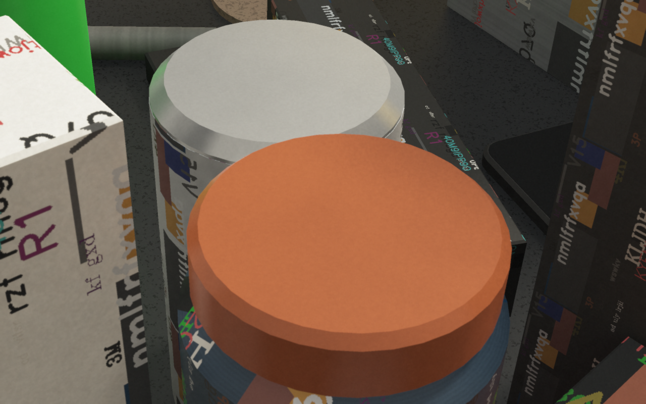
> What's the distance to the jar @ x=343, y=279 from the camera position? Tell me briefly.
Around 0.169 m.
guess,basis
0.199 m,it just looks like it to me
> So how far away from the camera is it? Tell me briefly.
Close to 0.169 m.
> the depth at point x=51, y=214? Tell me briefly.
I'd estimate 0.148 m.
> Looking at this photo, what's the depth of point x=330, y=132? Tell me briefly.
About 0.245 m from the camera.
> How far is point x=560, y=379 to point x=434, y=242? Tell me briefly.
0.133 m
